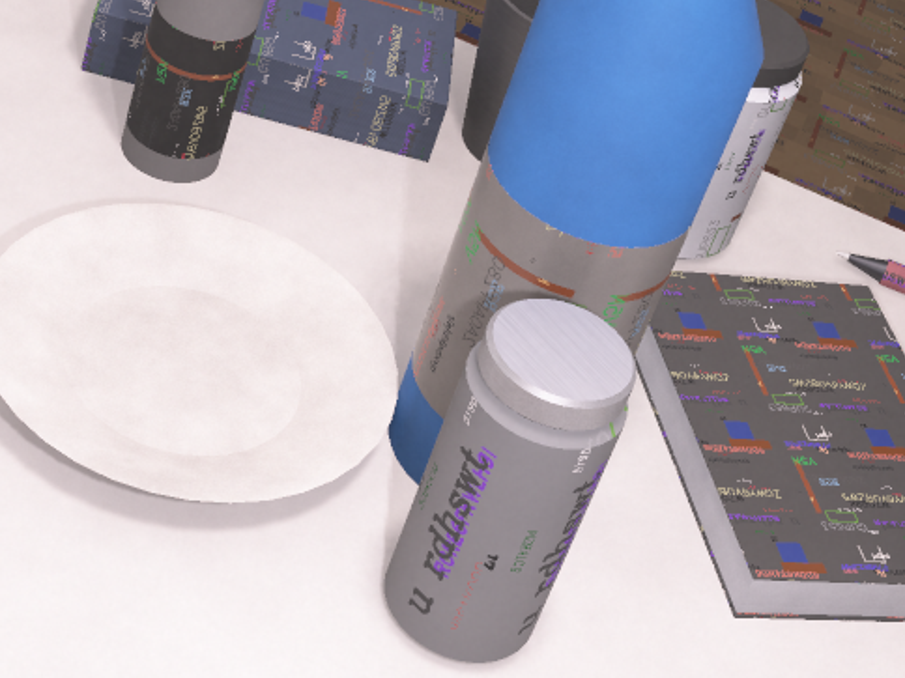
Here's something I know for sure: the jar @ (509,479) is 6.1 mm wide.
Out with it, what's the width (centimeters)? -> 6.1 mm can't be right. It looks like about 6.1 cm.
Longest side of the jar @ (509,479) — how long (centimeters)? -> 14.9 cm
